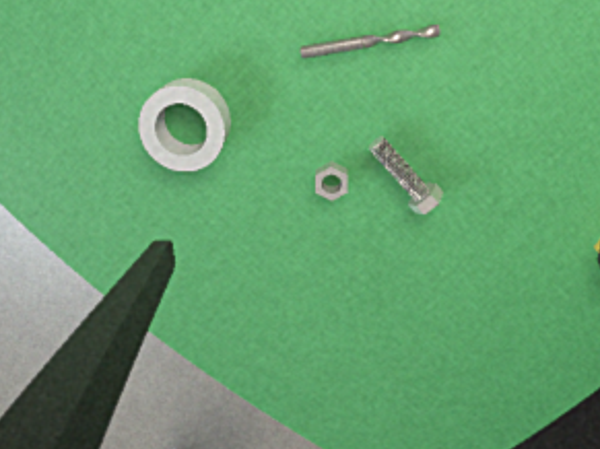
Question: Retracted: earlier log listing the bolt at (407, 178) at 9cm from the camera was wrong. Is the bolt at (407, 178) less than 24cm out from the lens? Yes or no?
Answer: No

